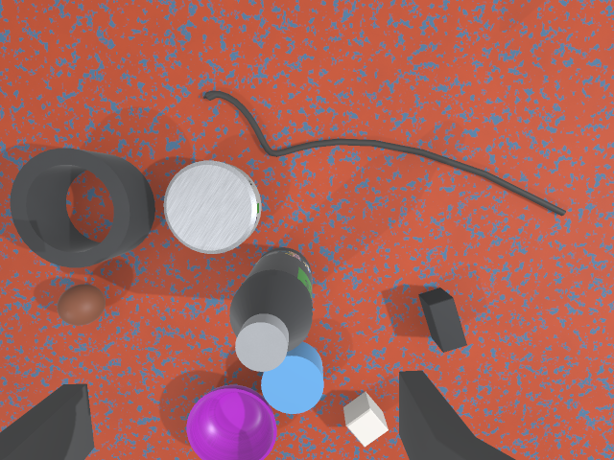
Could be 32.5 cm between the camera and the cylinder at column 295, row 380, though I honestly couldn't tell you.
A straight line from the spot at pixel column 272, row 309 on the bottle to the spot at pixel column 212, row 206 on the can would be 13.1 cm long.
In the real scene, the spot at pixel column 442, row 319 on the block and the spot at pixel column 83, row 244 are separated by 34.9 cm, point to point.
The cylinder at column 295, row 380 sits 32.6 cm from the camera.
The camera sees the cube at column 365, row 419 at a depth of 33.3 cm.
